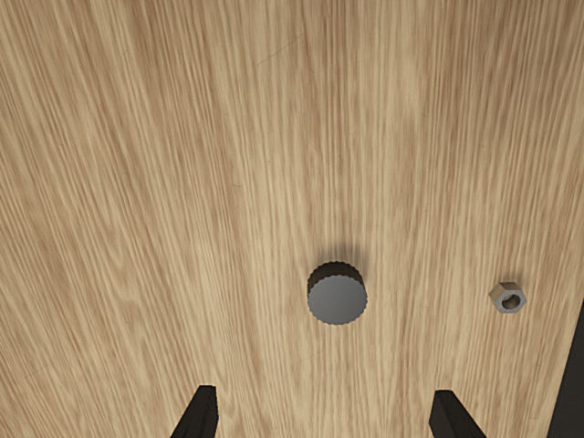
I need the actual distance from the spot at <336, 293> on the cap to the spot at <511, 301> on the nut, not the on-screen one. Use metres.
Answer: Going straight from the spot at <336, 293> on the cap to the spot at <511, 301> on the nut covers 0.107 m.
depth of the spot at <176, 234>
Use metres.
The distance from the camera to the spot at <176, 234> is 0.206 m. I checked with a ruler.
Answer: The spot at <176, 234> has a depth from the camera of 0.206 m.
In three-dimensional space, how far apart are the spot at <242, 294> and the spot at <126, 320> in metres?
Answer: In the real scene, the spot at <242, 294> and the spot at <126, 320> are separated by 0.077 m, point to point.
